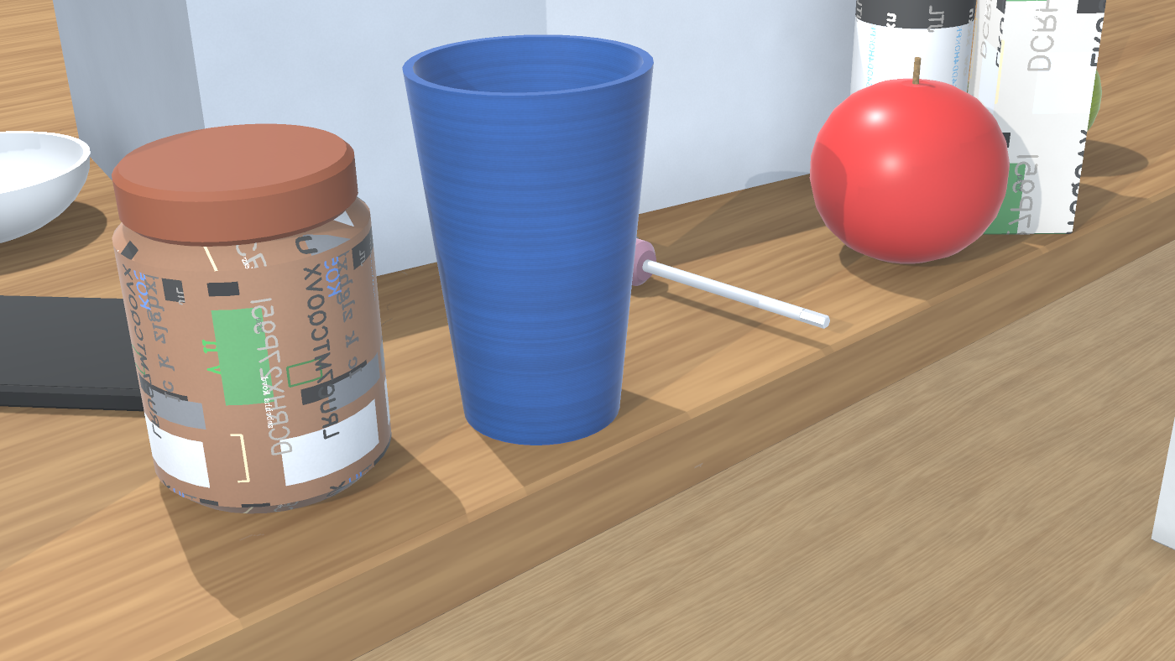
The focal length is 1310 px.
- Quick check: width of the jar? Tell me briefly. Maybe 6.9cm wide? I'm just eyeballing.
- Close to 6.8cm.
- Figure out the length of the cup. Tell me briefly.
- It's 12.8cm long.
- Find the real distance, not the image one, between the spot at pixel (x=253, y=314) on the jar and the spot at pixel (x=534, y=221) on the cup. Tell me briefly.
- That's roughly 8.2cm.
